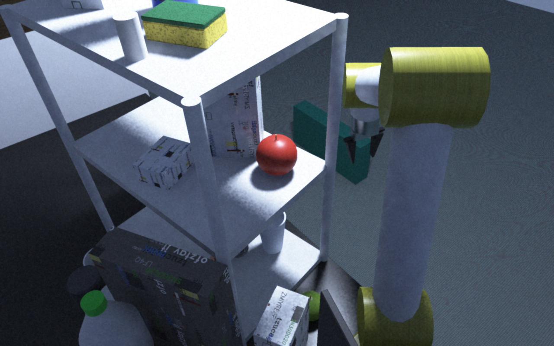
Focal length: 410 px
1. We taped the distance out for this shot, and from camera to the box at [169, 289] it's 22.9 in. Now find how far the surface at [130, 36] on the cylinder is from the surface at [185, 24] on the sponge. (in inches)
2.6
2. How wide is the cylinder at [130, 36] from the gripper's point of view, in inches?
1
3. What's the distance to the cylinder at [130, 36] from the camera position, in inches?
18.6
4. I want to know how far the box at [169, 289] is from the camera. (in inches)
22.9
